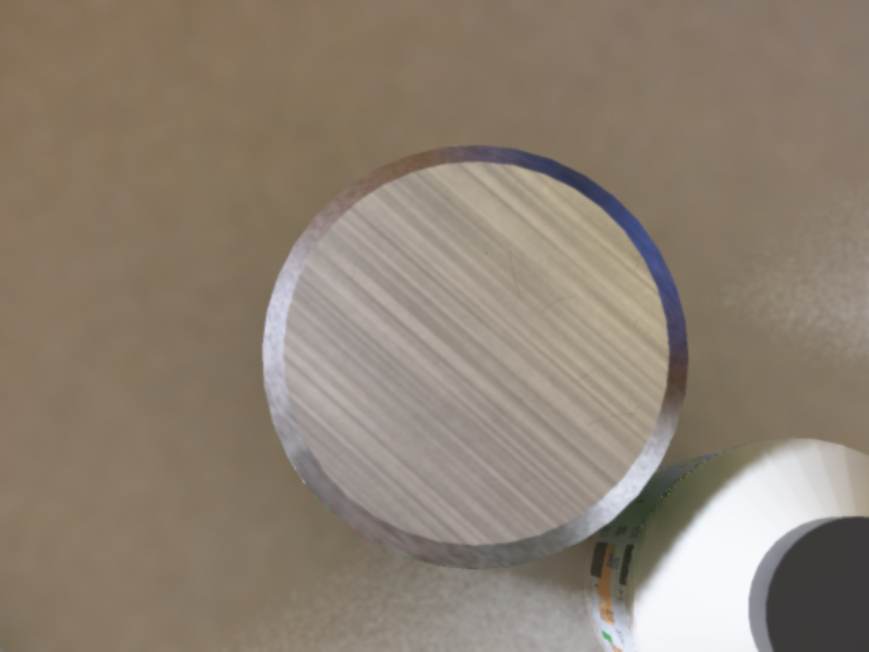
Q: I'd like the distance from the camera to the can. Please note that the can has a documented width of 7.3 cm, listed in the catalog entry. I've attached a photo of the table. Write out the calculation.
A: True size ≈ 7.3 cm (your figure)
Opposite edges: (325, 207), (625, 507)
Size in pixels = √((625 - 325)² + (507 - 207)²) = 424 px
Focal length ≈ 1500 px
Distance = focal length × true size / size in pixels = 1500 × 7.3 / 424 = 25.8 cm
